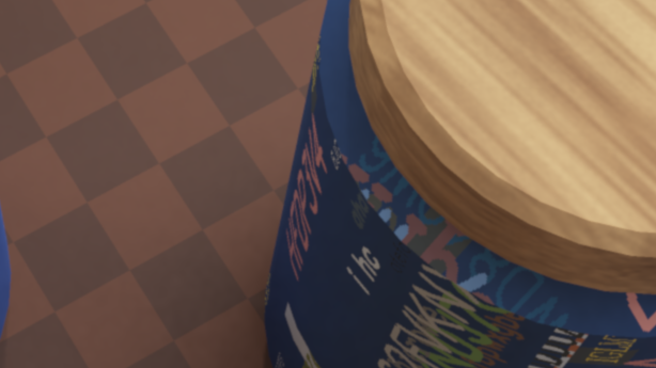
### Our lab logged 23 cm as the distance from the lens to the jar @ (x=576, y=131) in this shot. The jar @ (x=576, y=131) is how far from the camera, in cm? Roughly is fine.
23 cm.

